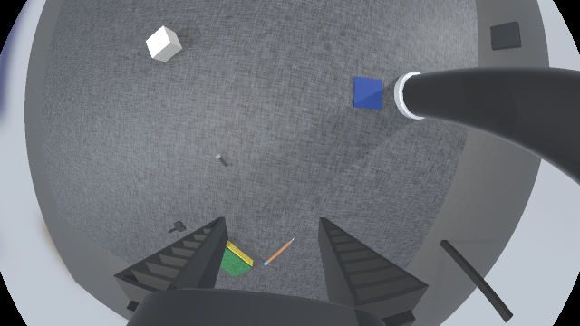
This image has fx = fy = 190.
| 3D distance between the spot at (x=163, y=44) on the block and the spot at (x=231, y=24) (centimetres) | 12.1 |
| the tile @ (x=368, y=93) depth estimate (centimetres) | 29.8 |
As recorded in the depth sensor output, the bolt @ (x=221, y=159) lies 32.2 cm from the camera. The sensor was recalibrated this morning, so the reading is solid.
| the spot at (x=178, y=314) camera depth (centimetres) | 2.3 |
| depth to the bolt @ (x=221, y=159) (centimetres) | 32.2 |
